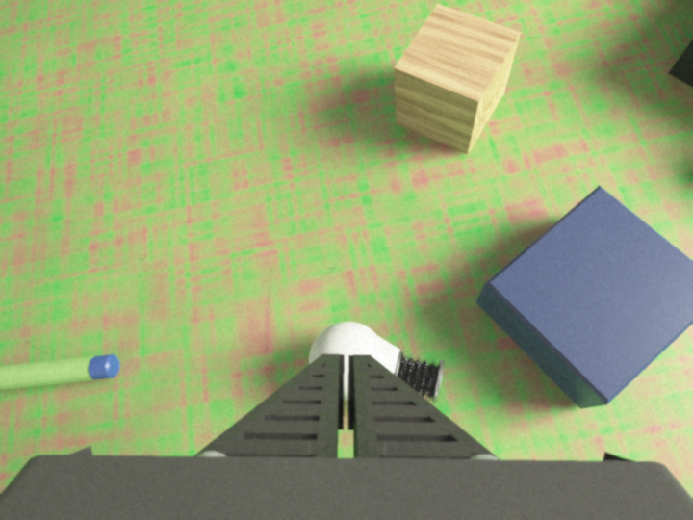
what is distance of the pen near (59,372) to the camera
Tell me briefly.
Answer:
Its depth is about 20.2 cm.
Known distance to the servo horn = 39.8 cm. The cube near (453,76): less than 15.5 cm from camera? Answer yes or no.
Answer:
no
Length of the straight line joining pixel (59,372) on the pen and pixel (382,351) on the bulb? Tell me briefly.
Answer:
The distance is about 13.7 cm.
